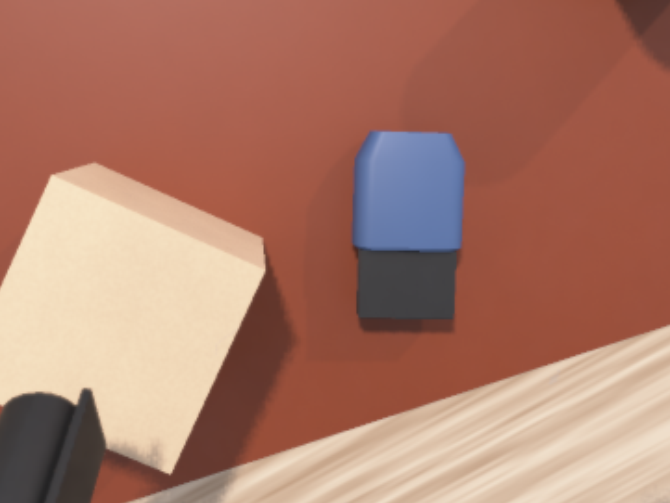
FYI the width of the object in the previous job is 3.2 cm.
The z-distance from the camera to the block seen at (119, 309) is 14.2 cm.
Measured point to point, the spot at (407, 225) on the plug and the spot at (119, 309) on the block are 6.2 cm apart.
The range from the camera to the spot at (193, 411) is 14.6 cm.
